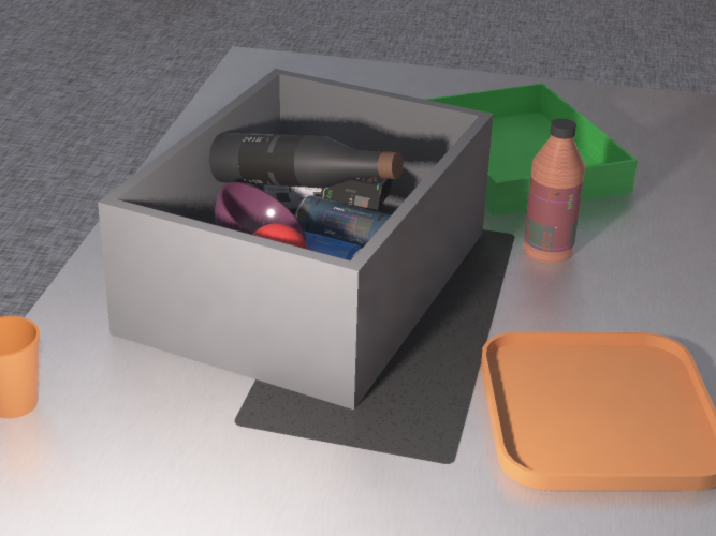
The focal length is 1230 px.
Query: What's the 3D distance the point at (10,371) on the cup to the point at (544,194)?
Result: 659 mm
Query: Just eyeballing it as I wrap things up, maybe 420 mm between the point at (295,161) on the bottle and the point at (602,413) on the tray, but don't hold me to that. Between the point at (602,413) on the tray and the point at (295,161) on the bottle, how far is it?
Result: 439 mm
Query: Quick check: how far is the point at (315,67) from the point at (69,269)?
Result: 698 mm
